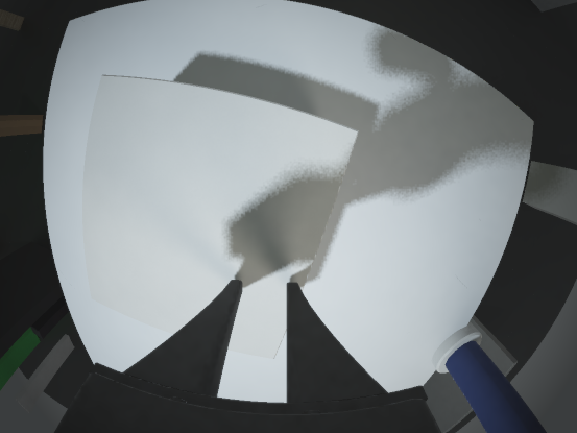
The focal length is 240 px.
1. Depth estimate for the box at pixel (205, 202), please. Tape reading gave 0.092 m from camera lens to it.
You said it's 0.092 m.
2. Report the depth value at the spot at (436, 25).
The depth is 0.597 m.
